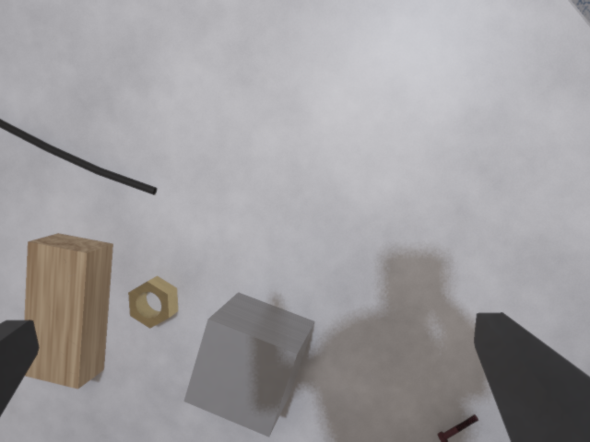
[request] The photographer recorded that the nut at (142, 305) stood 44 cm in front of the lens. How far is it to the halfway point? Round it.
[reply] 22 cm.
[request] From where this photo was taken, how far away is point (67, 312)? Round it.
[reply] 42 cm.
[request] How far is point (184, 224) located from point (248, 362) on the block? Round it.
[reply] 13 cm.
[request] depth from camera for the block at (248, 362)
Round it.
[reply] 37 cm.
